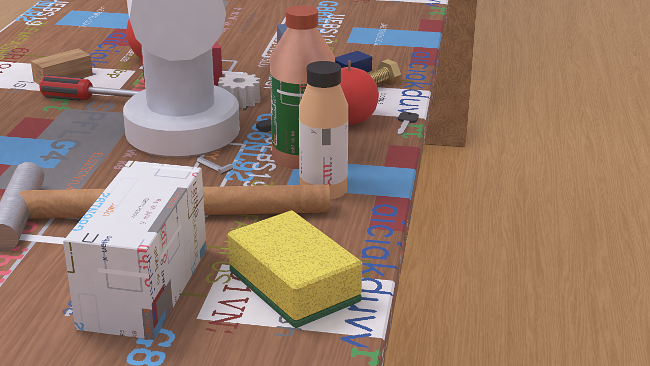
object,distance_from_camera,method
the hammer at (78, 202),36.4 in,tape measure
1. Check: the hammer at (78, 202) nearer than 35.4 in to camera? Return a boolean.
false
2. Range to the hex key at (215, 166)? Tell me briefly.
The camera is 40.3 in from the hex key at (215, 166).
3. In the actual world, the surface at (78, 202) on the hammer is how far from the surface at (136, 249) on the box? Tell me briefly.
Straight line: 8.1 in.
